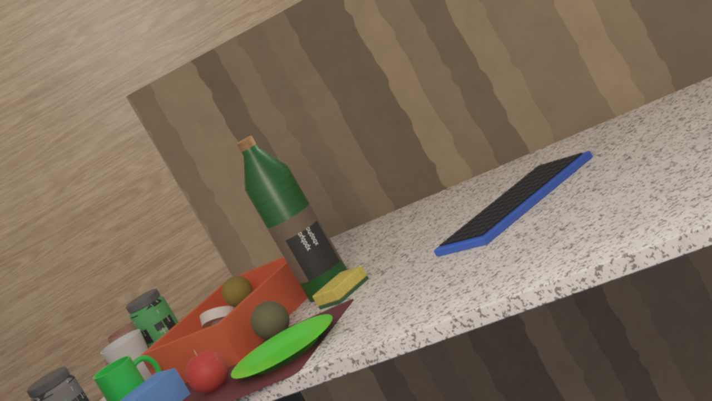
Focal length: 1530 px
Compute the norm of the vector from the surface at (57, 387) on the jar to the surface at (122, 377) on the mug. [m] Looks like 0.12 metres.
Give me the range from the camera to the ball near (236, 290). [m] Estimated at 2.76 metres.
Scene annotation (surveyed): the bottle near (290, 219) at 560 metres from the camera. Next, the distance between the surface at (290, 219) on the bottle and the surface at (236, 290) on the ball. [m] My estimate is 0.18 metres.
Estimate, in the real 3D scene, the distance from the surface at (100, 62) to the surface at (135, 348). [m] About 2.29 metres, straight-line.
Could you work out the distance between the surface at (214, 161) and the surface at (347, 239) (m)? Looks like 0.37 metres.
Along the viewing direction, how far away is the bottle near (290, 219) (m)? About 2.68 metres, going by the photo. Is 560 metres a typo?
